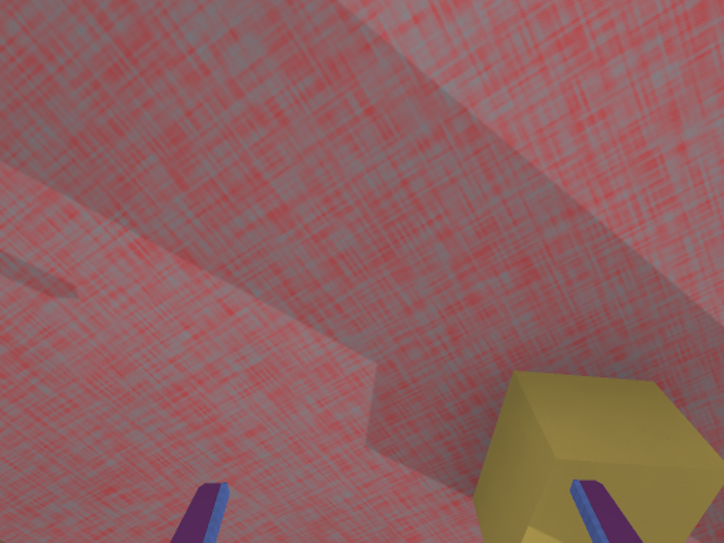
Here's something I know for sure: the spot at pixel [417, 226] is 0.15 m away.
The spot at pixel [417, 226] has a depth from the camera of 0.15 m.
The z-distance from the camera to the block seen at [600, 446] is 0.15 m.
